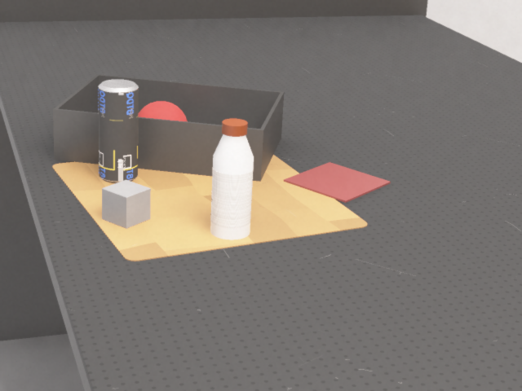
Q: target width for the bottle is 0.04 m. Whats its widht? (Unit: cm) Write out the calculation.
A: Distance ≈ 124.1 cm
Endpoints: (212, 178), (252, 180)
Size in the image = √((252 − 212)² + (180 − 178)²) = 40 px
Focal length ≈ 1040 px
True size = distance × size in the image ÷ focal length = 124.1 × 40 ÷ 1040 = 4.8 cm
